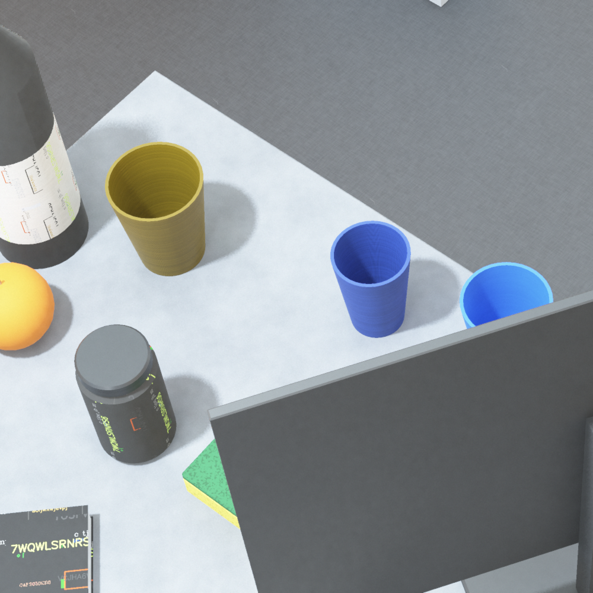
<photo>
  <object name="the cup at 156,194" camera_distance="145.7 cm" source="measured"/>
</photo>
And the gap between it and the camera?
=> 145.7 cm.
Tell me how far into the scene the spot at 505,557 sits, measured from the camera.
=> ~119.6 cm.
